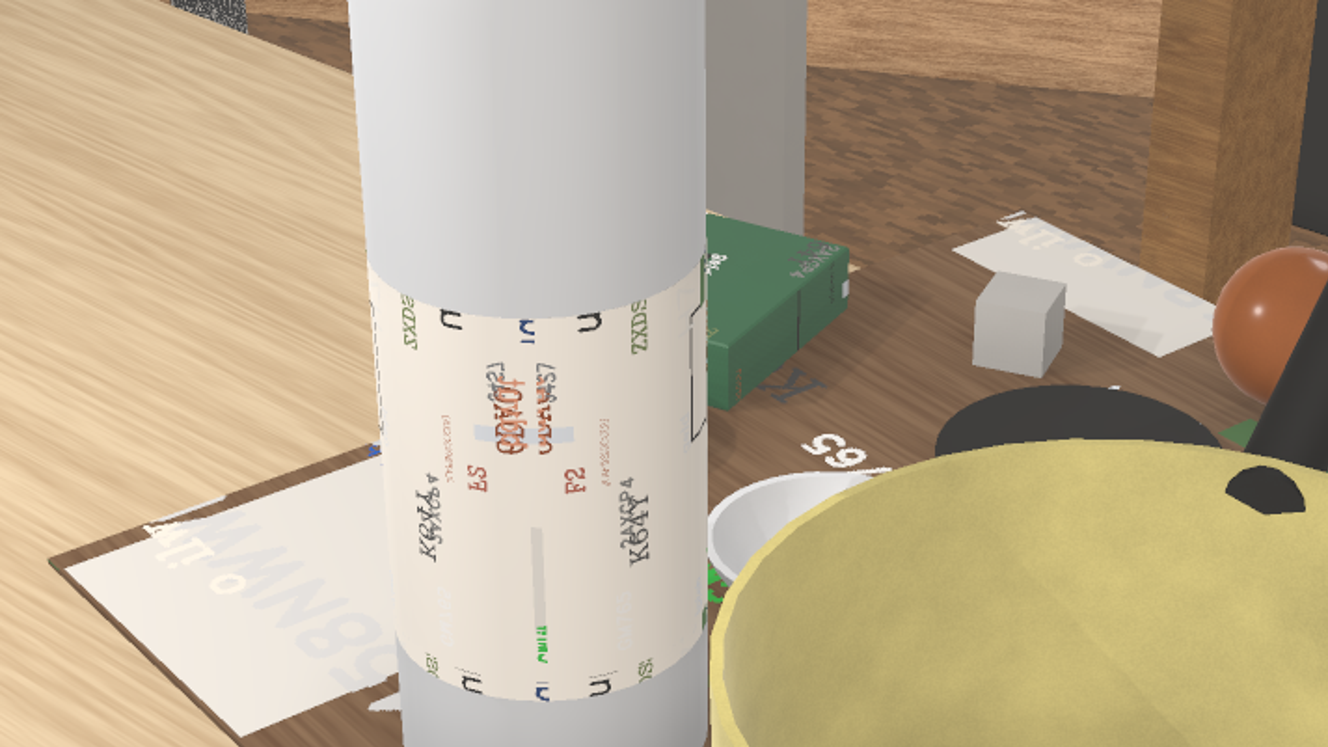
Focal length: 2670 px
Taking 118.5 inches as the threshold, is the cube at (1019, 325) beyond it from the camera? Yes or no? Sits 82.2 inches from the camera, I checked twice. No
